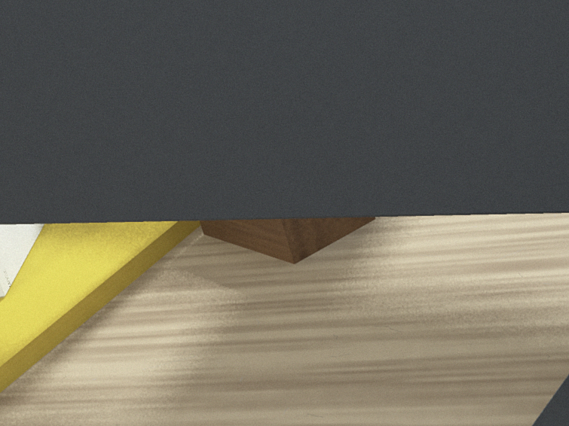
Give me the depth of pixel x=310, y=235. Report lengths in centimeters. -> 58.5 centimetres
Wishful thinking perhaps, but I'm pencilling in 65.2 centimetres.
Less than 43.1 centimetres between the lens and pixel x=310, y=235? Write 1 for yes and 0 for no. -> 0
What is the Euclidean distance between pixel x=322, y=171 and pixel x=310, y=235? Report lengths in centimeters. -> 18.9 centimetres
